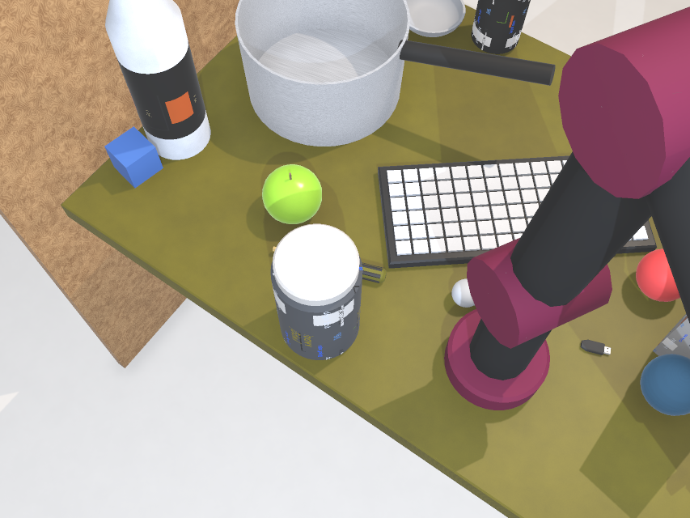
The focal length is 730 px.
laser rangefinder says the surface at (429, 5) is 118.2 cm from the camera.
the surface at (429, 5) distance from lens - 118.2 cm.
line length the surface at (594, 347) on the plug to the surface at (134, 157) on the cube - 64.9 cm.
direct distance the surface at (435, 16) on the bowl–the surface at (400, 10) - 16.5 cm.
